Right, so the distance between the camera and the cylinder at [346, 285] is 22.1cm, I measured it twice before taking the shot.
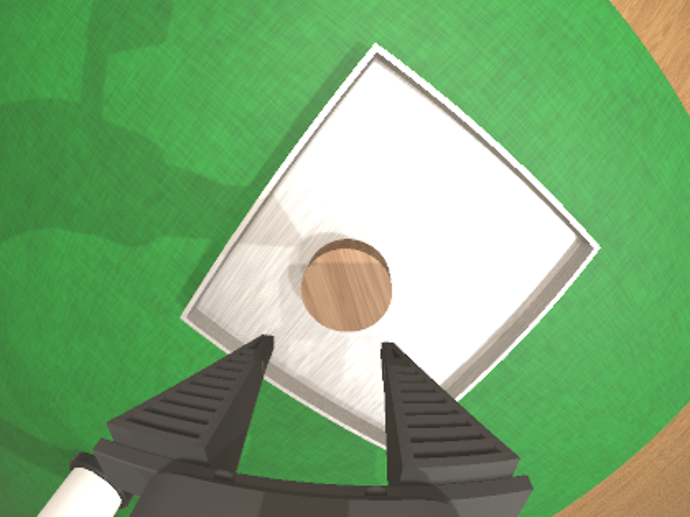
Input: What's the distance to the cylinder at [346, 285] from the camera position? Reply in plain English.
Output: The depth is 22.1cm.
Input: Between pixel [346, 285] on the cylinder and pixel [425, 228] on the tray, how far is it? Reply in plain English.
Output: I get 6cm.
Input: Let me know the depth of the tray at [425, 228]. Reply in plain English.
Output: 22.8cm.
